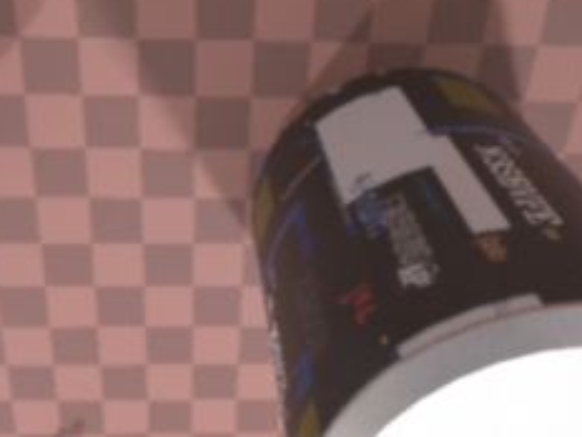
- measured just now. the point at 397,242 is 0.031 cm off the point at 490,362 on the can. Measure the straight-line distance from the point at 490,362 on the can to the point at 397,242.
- Roughly 0.031 m. The 0.031 cm figure must have the wrong number or unit.
